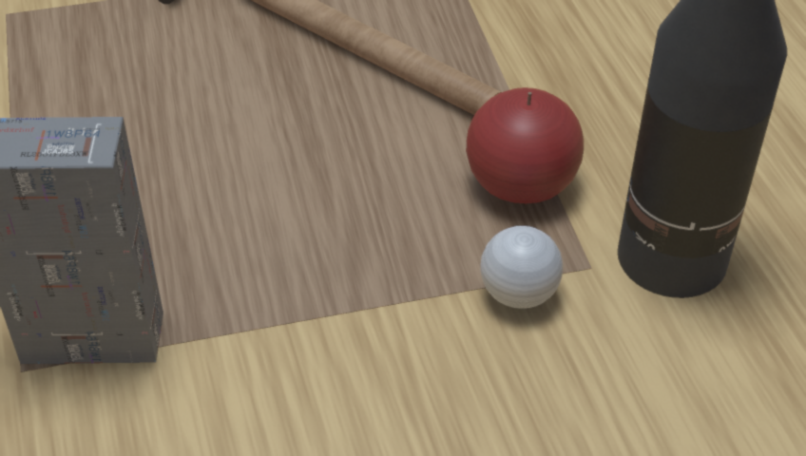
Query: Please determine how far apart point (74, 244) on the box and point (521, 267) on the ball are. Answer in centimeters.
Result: Approximately 27.6 centimetres.
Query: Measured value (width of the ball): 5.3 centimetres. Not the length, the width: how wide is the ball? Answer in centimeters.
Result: 5.3 centimetres wide.
